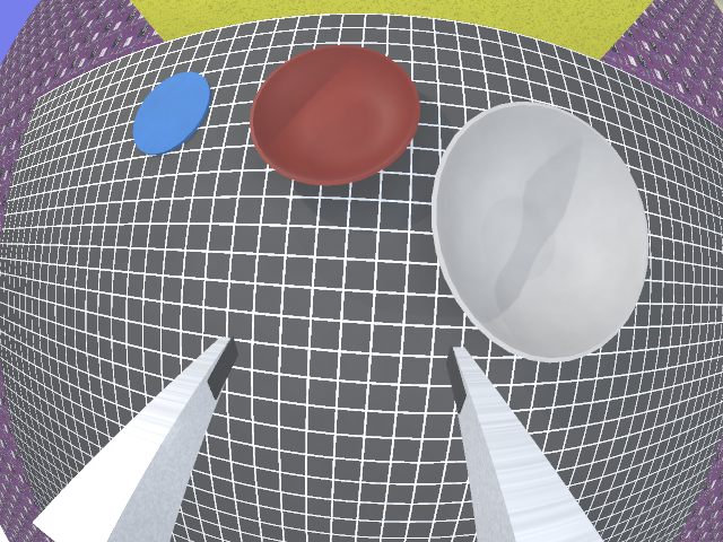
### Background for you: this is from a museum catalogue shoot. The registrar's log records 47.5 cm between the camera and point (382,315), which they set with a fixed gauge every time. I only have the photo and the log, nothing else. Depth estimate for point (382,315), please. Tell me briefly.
The z-distance from the camera to point (382,315) is 47.5 cm.

